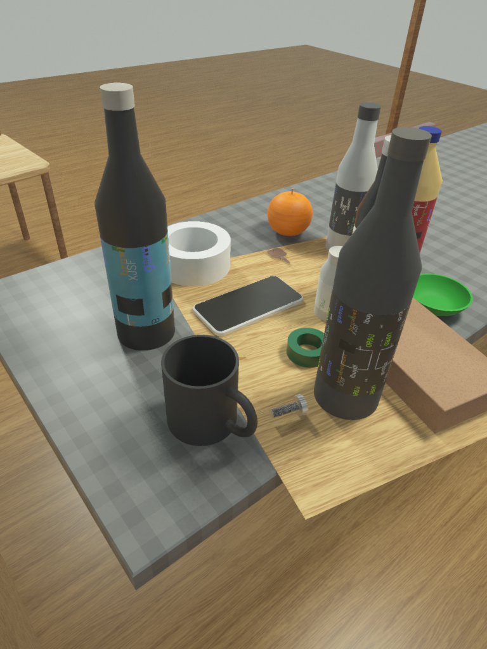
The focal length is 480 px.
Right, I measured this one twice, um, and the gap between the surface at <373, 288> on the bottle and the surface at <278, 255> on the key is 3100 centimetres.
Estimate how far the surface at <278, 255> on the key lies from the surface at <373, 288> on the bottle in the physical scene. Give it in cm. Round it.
About 38 centimetres, going by the photo. Is 3100 centimetres a typo?
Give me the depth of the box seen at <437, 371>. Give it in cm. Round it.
Roughly 55 centimetres.
